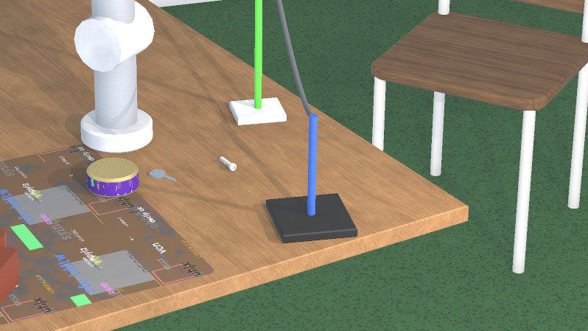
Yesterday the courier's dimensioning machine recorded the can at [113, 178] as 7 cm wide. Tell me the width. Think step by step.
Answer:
Physical span = 7.0 cm (your figure)
There's nothing to calculate: the width is 7.0 cm.
